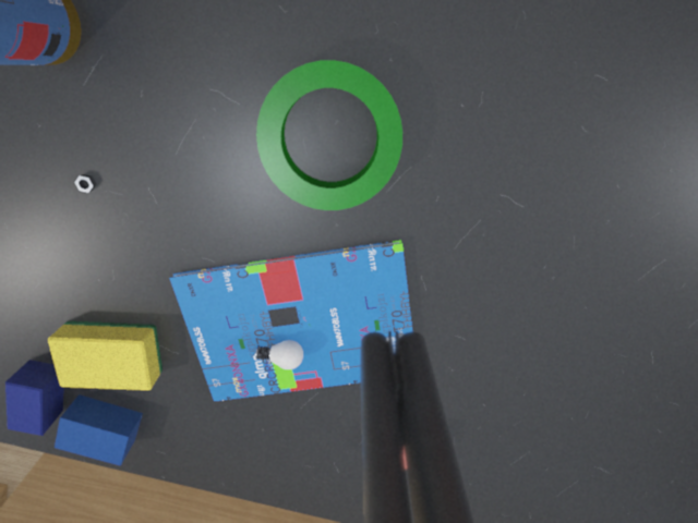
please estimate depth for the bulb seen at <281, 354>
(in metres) Roughly 0.409 metres.
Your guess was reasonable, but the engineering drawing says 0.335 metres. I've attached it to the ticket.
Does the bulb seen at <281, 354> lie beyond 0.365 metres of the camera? No.
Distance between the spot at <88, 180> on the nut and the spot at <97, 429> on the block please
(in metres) I get 0.207 metres.
